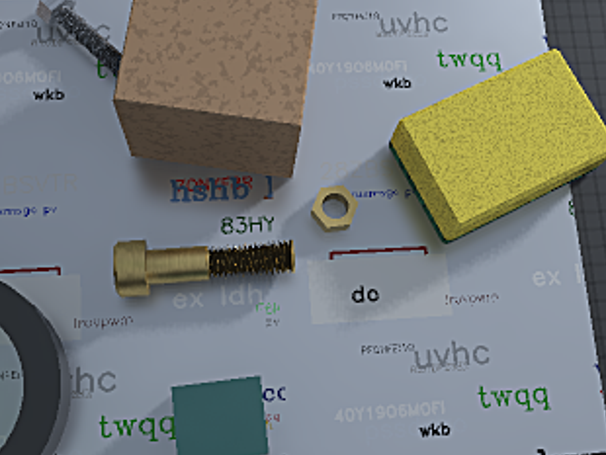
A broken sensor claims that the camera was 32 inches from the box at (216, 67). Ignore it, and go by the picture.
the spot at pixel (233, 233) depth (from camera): 17 inches.
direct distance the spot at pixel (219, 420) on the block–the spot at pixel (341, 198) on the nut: 5 inches.
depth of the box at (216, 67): 15 inches.
